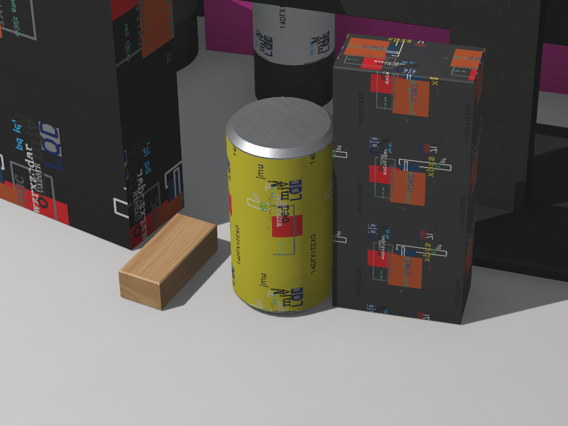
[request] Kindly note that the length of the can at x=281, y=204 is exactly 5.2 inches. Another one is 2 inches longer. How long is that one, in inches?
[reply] 7.2 inches
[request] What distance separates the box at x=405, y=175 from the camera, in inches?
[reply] 37.4 inches
